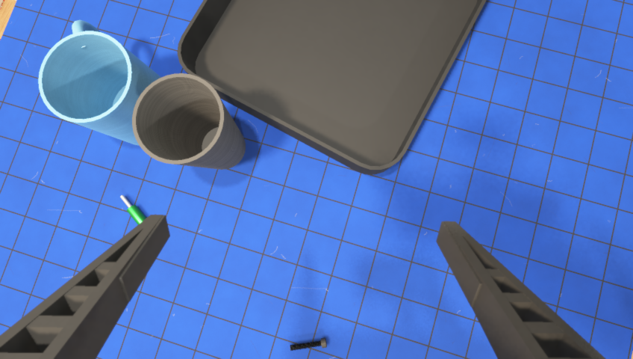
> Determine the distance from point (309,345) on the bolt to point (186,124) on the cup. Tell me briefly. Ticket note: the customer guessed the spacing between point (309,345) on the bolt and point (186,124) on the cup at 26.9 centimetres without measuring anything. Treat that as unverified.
Around 25.7 centimetres, point to point.
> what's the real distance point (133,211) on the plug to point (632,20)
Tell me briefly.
Somewhere around 59.7 centimetres.
